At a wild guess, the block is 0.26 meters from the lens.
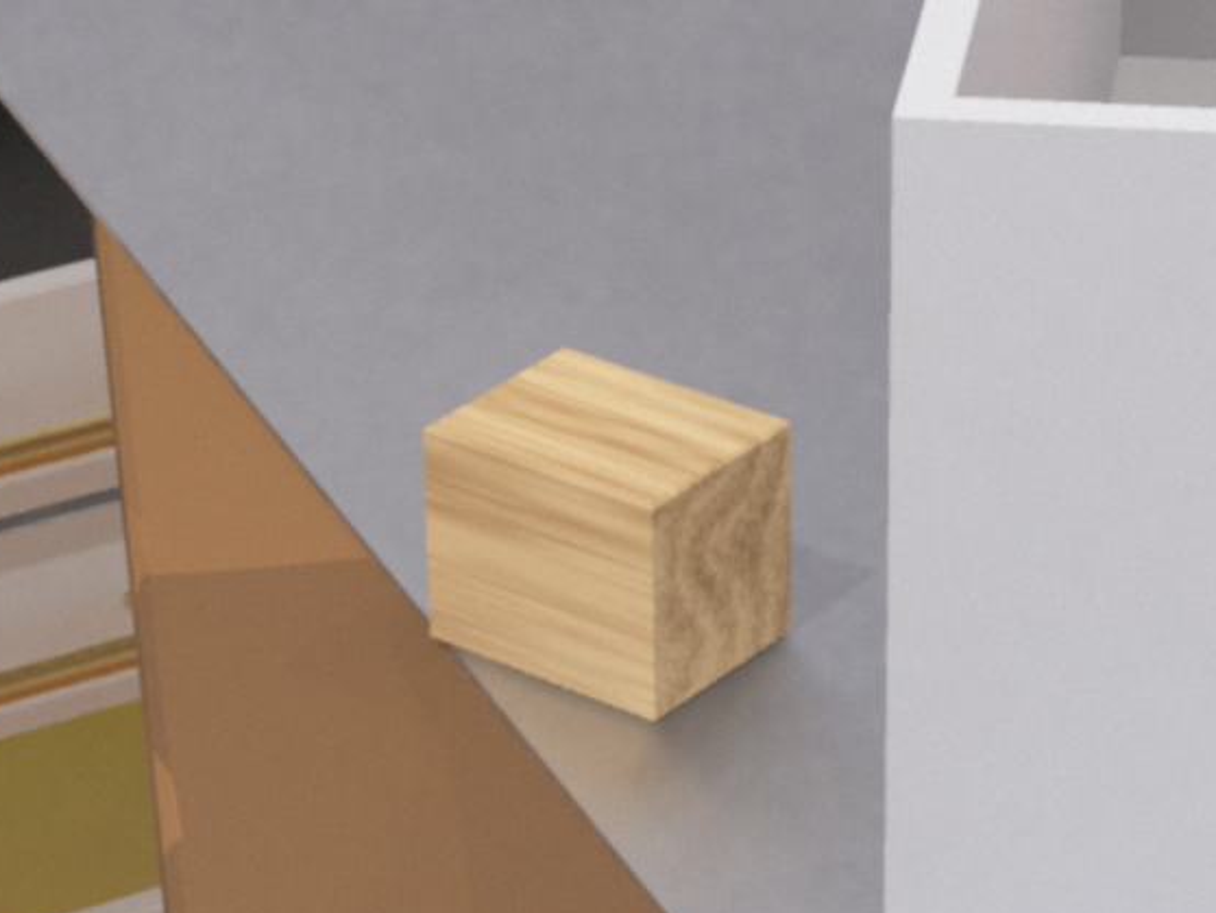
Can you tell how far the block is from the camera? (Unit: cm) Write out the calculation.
Actual span ≈ 5.4 cm
Edge pixels: (425, 473), (789, 593)
Apparent span = √((789 − 425)² + (593 − 473)²) = 383 px
Focal length ≈ 5280 px
Depth = focal length × actual span / apparent span = 5280 × 5.4 / 383 = 74.4 cm
